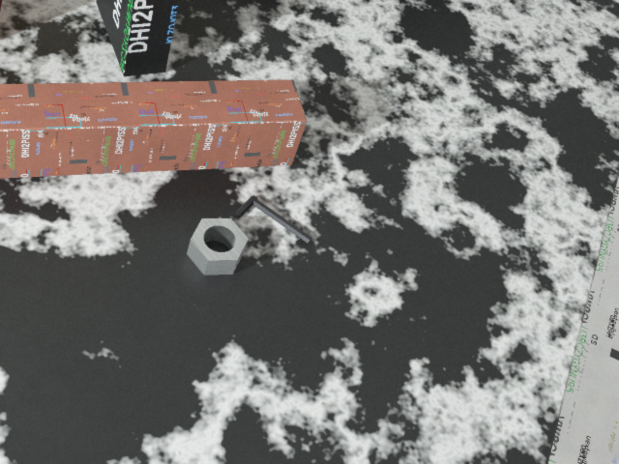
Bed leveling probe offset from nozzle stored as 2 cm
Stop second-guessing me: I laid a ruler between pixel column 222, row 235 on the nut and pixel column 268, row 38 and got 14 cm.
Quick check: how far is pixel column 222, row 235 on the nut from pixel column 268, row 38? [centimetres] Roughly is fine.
14 cm.

